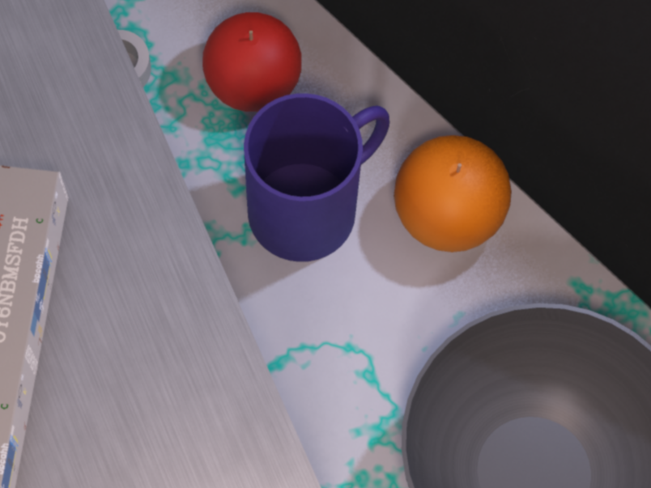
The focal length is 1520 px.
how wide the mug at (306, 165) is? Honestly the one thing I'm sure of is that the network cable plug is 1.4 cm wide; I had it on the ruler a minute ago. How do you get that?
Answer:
Distance from the camera ≈ 103.9 cm
Edges: (244, 151), (357, 191)
Size in pixels = √((357 - 244)² + (191 - 151)²) = 120 px
Real size = distance from the camera · size in pixels / focal length = 103.9 · 120 / 1520 = 8.2 cm
